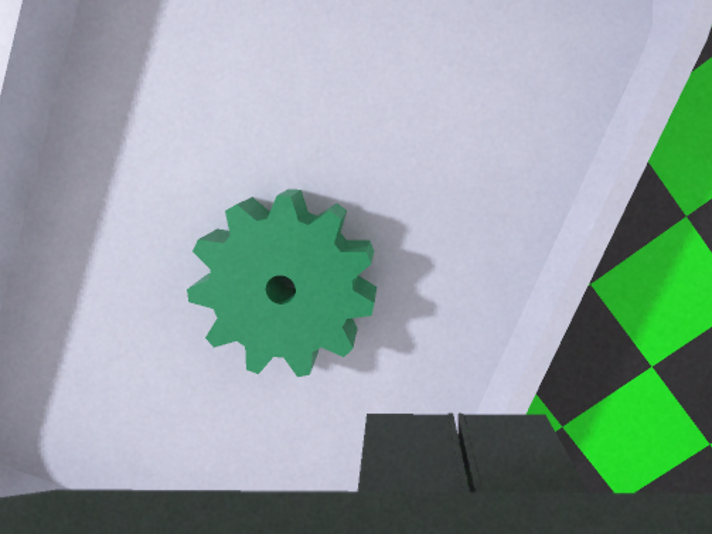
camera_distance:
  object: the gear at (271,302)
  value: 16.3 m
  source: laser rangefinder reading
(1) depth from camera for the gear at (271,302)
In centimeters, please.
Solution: That 16.3 m doesn't fit this picture. I'd estimate 16.3 centimeters.
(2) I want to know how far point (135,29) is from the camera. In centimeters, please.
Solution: ~16.4 centimeters
